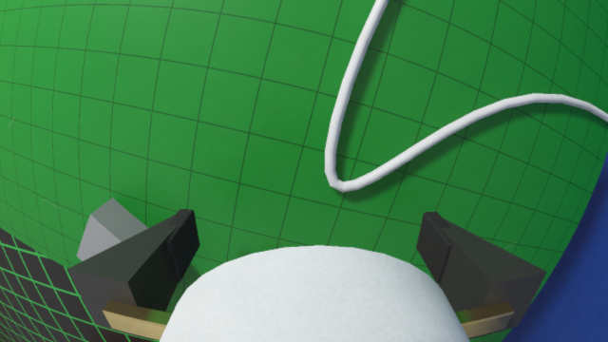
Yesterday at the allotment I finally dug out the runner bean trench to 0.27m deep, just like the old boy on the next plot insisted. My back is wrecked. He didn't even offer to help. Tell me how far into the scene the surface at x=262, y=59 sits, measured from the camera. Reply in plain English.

The camera is separated from the surface at x=262, y=59 by 0.12m.

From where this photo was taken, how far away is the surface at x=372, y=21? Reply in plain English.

The surface at x=372, y=21 is at a depth of 0.109m.

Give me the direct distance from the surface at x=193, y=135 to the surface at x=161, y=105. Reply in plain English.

The vector from the surface at x=193, y=135 to the surface at x=161, y=105 has a length of 0.022m.

